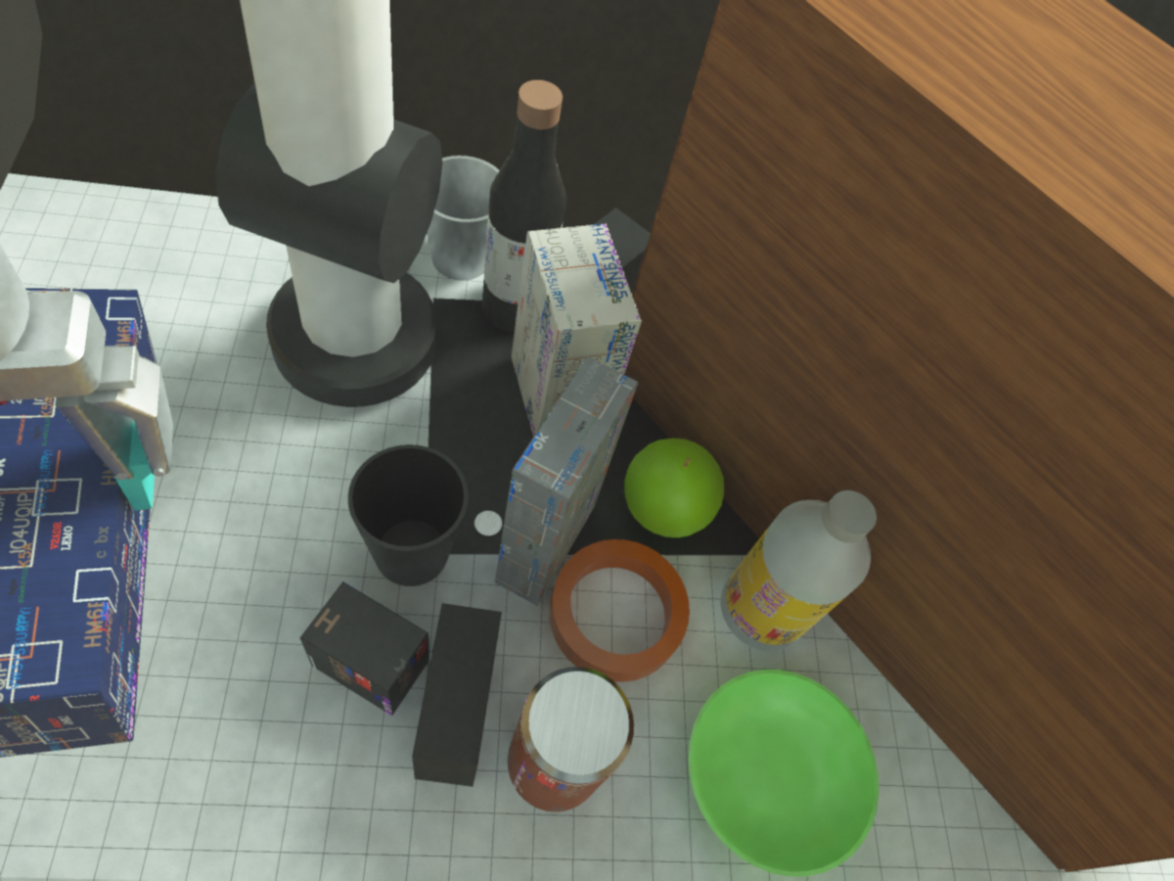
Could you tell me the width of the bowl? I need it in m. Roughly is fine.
0.13
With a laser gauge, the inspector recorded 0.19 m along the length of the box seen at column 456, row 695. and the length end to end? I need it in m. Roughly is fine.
0.19
